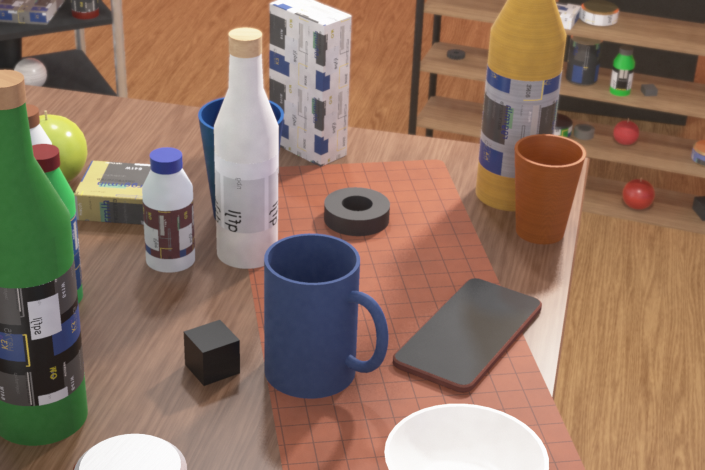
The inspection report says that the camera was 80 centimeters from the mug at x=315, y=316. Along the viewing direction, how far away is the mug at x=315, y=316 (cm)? 80 centimeters.
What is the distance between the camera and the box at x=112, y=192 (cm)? 100.1 centimeters.
